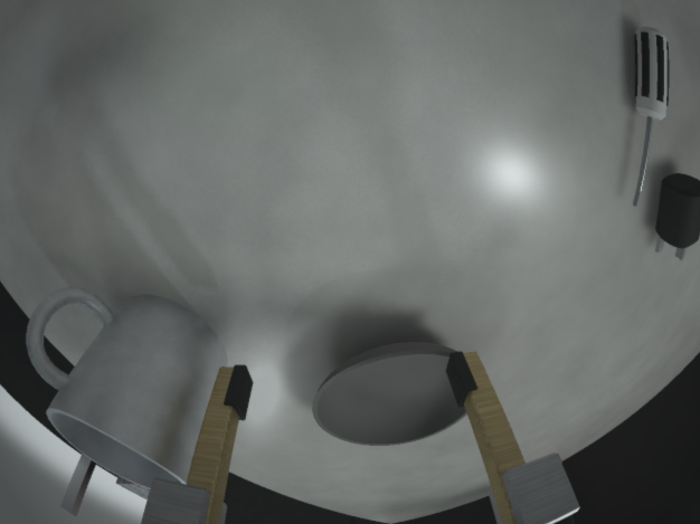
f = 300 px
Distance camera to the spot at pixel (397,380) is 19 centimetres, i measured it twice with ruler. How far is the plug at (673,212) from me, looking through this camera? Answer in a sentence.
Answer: That's 11.5 centimetres.
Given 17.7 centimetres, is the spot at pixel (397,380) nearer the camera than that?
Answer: no
